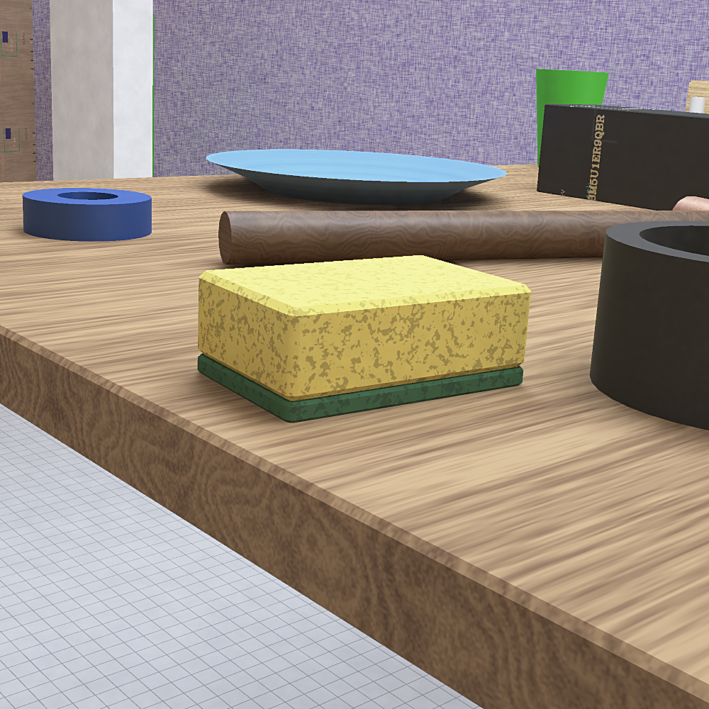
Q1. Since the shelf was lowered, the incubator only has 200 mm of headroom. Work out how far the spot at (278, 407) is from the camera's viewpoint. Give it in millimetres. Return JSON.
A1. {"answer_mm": 303}

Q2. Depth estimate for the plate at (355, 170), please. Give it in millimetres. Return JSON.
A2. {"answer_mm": 893}

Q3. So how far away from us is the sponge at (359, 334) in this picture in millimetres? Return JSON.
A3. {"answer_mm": 306}

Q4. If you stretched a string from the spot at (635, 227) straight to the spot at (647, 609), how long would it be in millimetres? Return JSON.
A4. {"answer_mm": 185}

